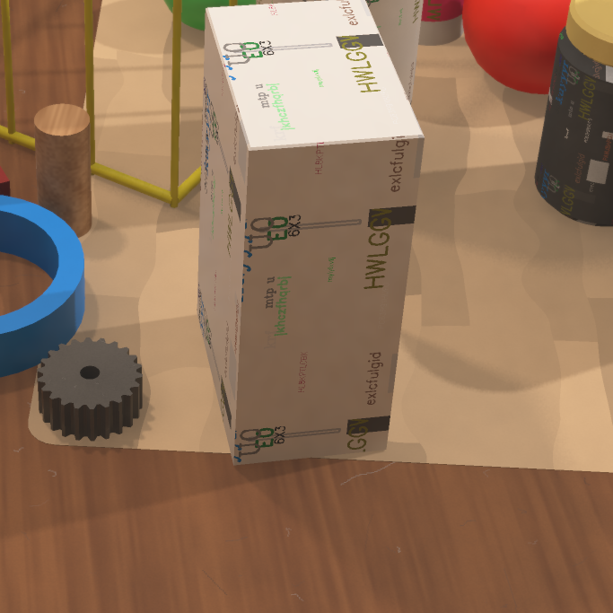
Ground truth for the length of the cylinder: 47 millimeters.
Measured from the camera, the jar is 723 millimeters away.
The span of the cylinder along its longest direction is 47 millimeters.
